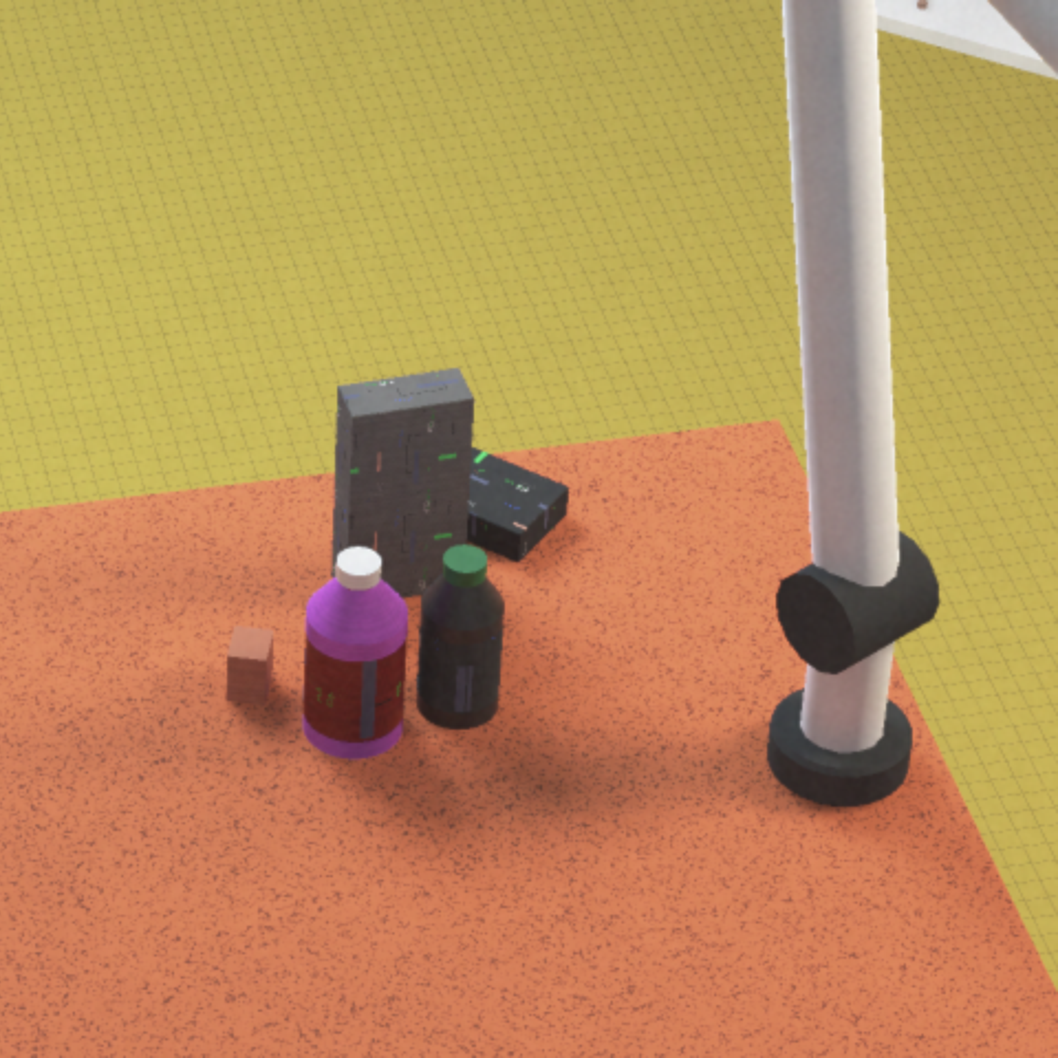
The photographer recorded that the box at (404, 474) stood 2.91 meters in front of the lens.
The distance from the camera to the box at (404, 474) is 2.91 meters.
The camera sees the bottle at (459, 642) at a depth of 2.83 meters.
